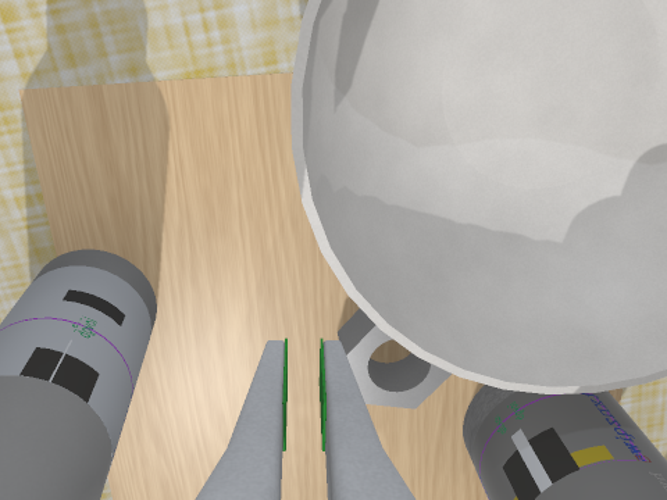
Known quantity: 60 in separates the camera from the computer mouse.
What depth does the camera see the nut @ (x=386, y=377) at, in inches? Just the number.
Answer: 10.2
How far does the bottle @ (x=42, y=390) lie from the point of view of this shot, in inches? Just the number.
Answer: 6.2
